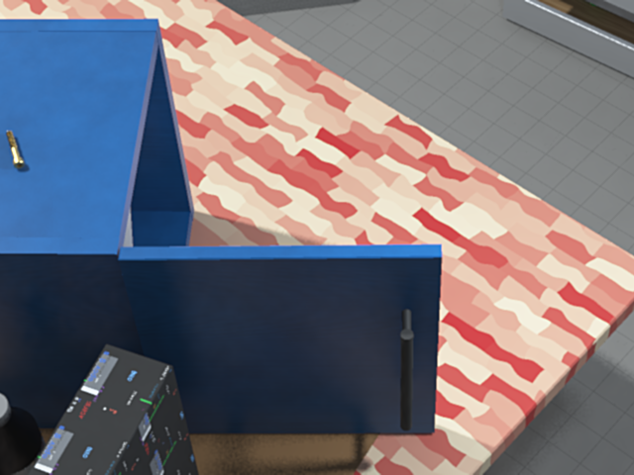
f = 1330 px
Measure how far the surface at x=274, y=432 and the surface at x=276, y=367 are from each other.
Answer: 4.7 in
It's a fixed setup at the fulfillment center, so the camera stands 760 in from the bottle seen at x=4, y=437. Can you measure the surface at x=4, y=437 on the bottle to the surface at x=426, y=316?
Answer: 15.2 in
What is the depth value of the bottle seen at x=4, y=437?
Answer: Roughly 46.2 in. The 760 in figure must have the wrong number or unit.
